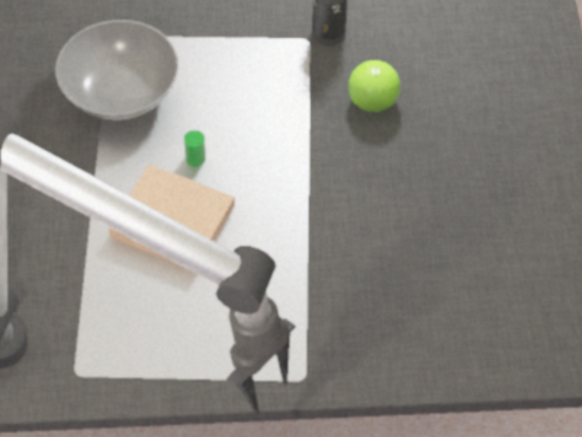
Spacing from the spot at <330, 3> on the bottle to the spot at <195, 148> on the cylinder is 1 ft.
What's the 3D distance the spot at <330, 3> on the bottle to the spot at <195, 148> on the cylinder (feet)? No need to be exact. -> I get 1 ft.
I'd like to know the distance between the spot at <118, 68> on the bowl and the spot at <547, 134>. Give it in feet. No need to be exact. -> Straight line: 2 ft.
